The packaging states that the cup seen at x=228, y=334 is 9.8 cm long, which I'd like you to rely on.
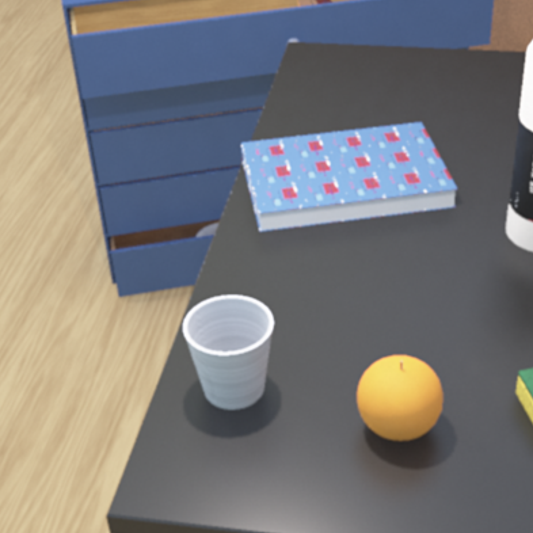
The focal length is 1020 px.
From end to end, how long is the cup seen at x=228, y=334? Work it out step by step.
True size = 9.8 cm (your figure)
No estimate is needed, so the answer is 9.8 cm.
